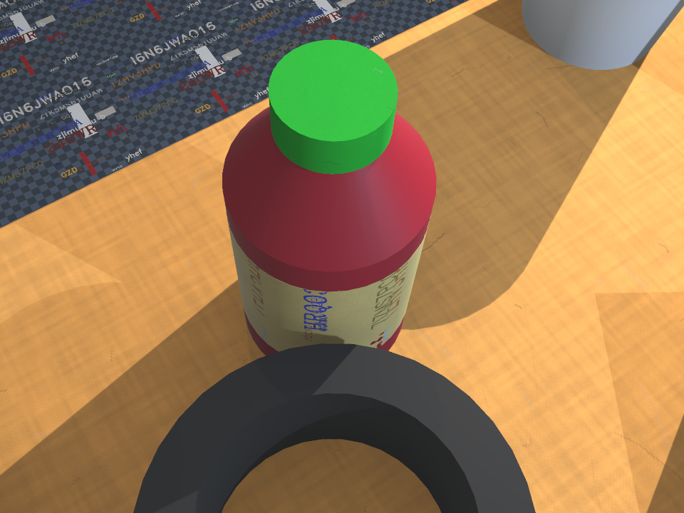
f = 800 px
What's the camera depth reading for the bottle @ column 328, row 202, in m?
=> About 0.194 m
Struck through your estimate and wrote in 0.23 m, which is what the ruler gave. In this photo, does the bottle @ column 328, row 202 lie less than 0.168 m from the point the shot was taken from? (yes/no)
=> No
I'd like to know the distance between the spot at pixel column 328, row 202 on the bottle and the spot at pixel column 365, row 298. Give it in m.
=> About 0.045 m
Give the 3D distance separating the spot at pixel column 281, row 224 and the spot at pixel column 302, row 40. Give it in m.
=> About 1.507 m
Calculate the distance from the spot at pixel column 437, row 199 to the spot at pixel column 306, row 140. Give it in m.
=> About 0.166 m
